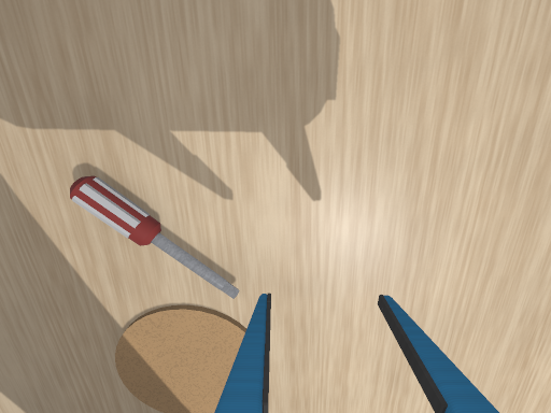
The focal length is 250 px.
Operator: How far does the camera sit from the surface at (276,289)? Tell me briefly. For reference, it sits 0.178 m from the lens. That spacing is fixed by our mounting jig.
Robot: The camera is 0.178 m from the surface at (276,289).
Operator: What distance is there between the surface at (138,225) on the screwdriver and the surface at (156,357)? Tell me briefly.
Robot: I get 0.119 m.
